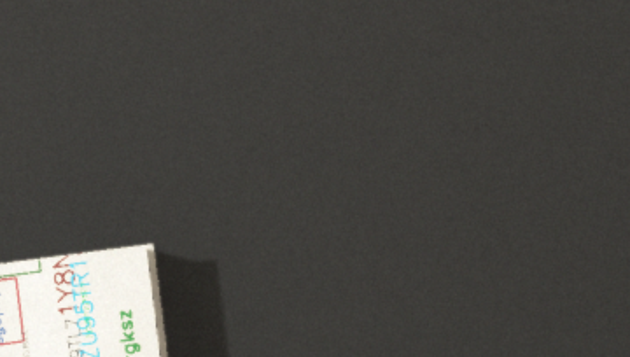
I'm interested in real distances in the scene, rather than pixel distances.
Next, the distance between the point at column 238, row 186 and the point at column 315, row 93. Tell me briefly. 4.3 centimeters
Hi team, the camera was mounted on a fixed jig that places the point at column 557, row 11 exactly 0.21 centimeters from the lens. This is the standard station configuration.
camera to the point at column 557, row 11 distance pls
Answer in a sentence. It looks closer to 42 centimeters, so I'd double-check that 0.21 centimeters.
